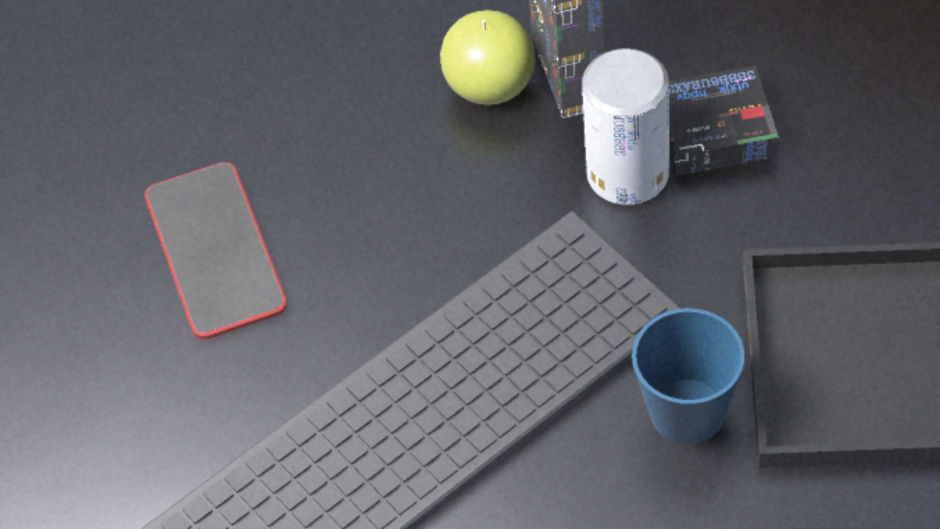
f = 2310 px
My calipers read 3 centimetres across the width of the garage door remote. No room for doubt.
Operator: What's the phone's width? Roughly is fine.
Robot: 7 centimetres.
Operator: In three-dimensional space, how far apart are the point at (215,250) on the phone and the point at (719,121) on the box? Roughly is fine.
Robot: 41 centimetres.
